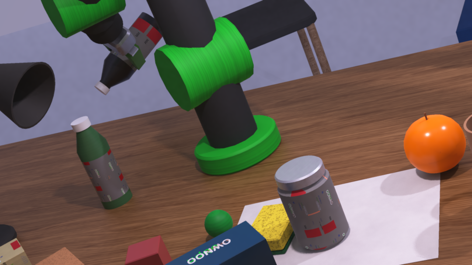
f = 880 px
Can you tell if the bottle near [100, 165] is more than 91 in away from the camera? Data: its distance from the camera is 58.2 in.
No

